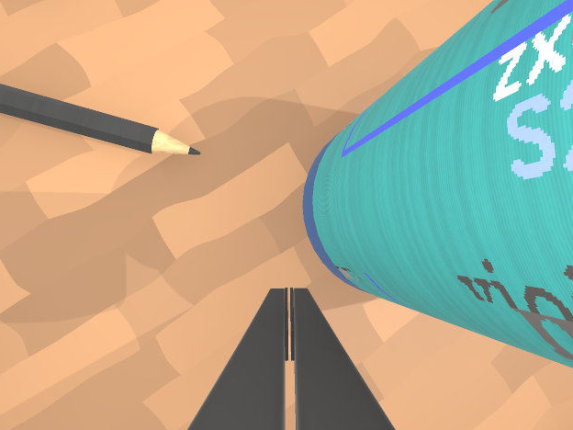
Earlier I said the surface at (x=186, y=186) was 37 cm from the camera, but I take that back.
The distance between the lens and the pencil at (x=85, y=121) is 12 cm.
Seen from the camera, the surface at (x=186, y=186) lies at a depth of 13.2 cm.
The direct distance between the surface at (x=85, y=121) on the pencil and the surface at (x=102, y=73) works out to 2 cm.
